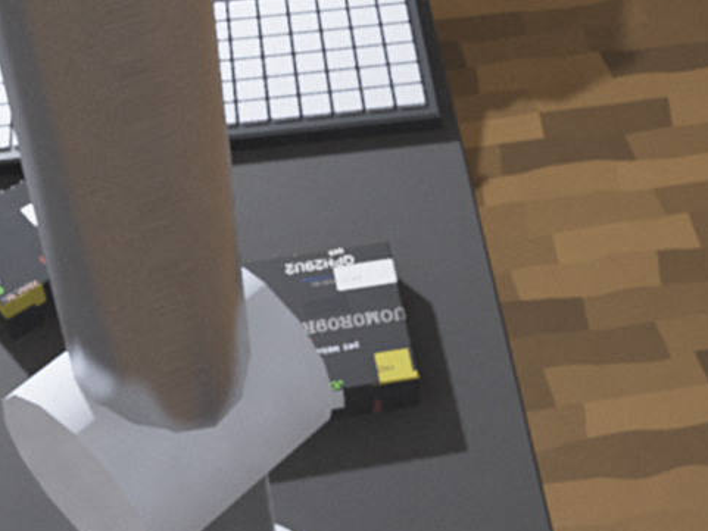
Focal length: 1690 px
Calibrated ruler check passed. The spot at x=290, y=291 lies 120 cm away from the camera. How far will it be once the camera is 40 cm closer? It works out to 80 cm.
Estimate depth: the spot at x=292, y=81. It's 136.1 cm away.
